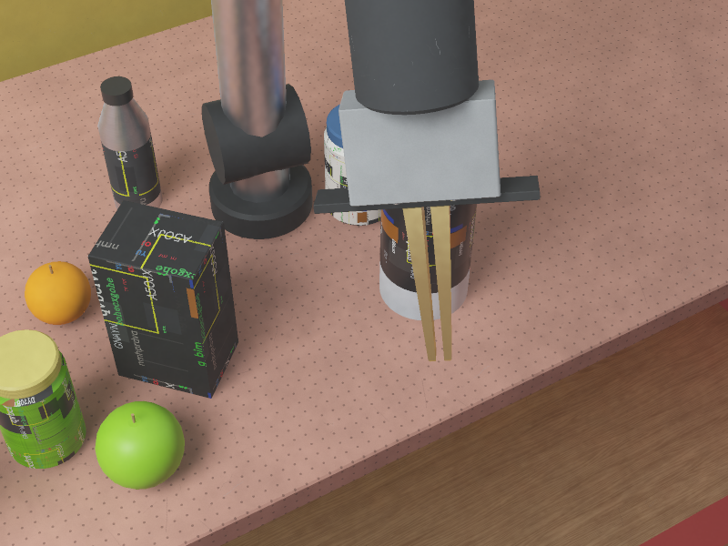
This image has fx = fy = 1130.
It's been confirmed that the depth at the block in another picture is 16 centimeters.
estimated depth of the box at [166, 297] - 94 centimeters.
